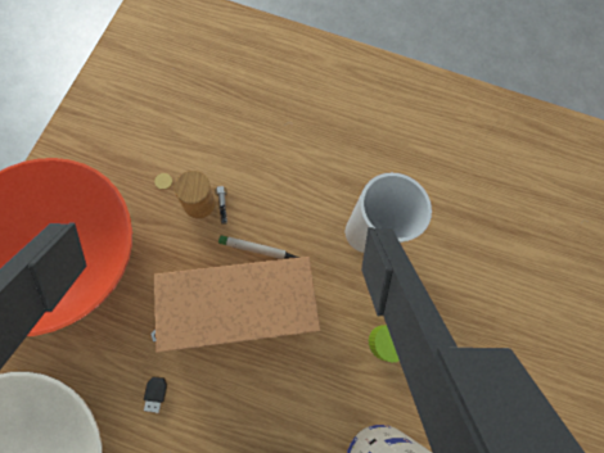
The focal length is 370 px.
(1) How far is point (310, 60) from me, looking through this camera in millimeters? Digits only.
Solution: 493
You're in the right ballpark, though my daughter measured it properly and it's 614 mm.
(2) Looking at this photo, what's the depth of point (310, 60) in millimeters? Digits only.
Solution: 614
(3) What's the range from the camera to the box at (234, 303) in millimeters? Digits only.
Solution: 410
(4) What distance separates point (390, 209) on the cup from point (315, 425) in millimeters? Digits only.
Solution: 291
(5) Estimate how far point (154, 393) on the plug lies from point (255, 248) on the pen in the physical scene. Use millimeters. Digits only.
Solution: 216
